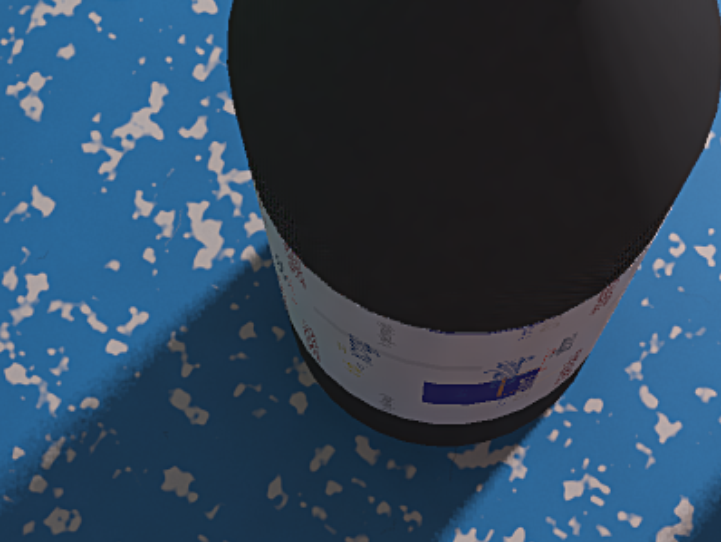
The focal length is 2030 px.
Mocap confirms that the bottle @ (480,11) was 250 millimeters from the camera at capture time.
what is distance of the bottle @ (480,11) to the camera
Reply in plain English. The depth is 250 millimeters.
